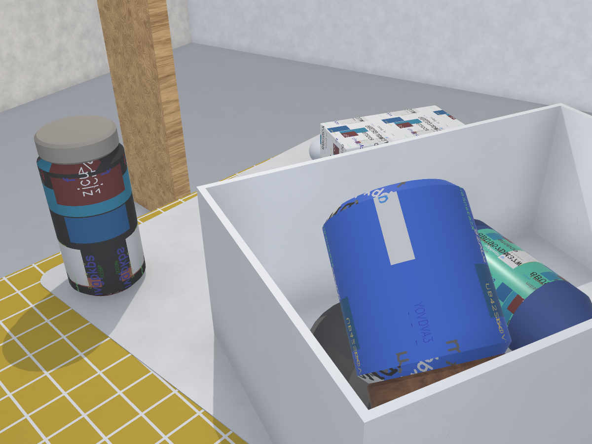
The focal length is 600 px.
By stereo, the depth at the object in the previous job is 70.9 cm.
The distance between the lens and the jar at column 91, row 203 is 42.5 cm.
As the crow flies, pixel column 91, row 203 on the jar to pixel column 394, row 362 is 24.5 cm.
